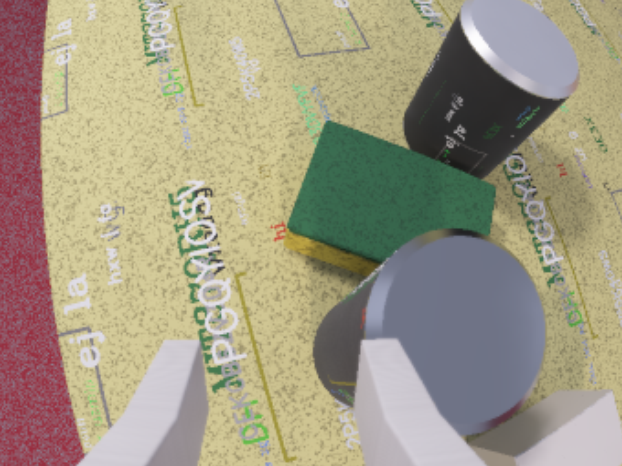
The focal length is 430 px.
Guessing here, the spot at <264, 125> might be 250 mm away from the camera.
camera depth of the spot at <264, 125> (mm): 274
